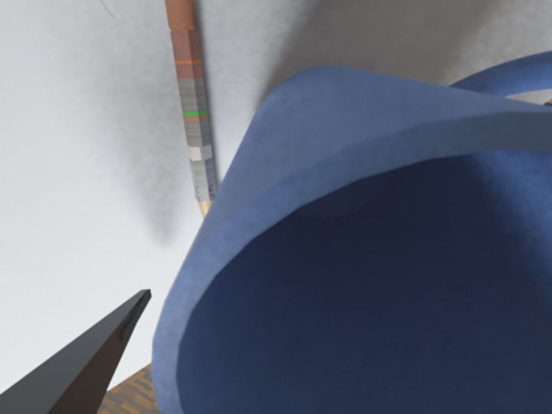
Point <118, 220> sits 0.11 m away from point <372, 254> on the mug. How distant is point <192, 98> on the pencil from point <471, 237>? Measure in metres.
0.09 m.

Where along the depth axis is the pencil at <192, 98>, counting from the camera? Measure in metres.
0.11 m.

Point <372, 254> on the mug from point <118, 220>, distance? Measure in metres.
0.11 m.

